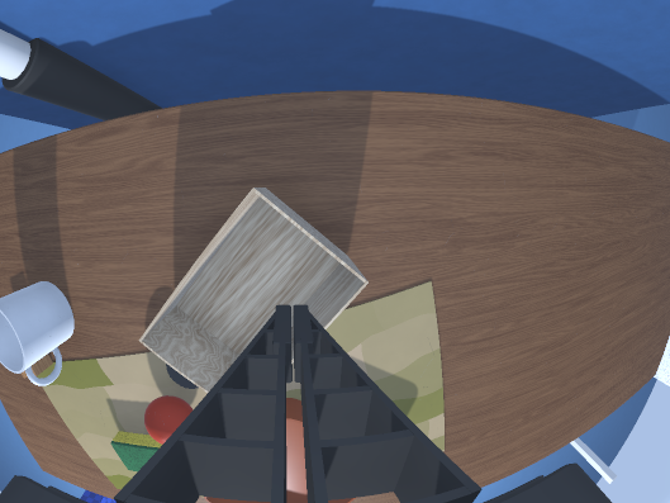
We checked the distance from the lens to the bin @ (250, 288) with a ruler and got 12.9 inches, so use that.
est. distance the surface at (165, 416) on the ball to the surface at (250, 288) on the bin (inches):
7.9
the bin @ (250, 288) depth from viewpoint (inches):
12.9
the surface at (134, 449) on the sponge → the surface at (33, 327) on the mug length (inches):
9.7
